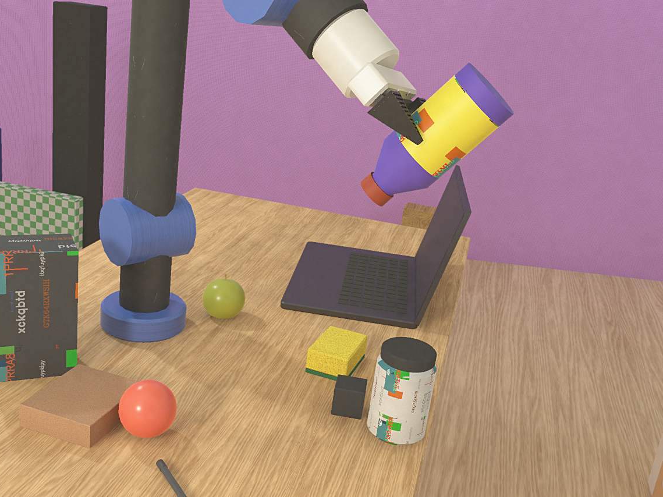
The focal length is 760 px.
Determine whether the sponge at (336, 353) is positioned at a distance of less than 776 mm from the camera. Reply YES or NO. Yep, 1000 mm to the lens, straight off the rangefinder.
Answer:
NO
